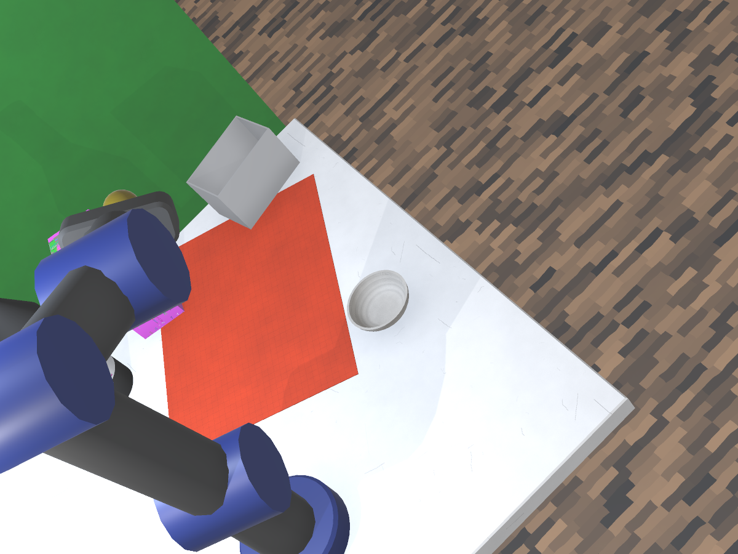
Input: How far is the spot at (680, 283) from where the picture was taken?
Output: 197.6 cm
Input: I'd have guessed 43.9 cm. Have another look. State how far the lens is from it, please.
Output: 197.6 cm
